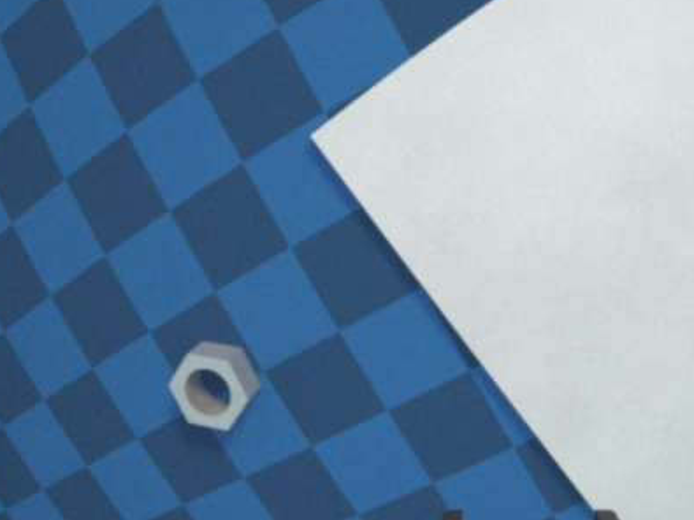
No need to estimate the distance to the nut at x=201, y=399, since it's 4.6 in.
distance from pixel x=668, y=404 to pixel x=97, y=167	4.1 in
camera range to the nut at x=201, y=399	4.6 in
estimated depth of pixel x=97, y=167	4.6 in
